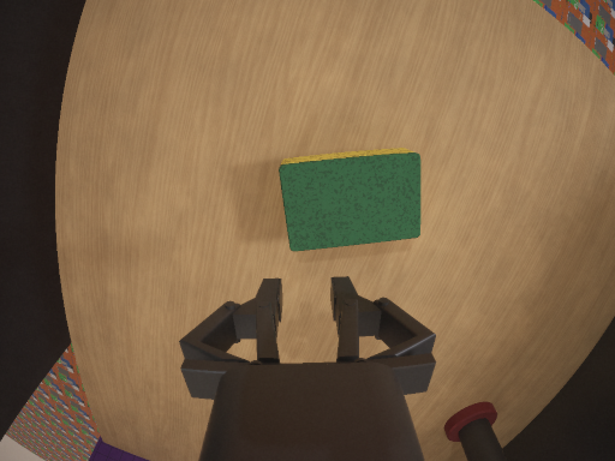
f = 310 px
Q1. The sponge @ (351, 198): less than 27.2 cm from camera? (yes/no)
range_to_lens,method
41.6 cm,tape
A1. No.

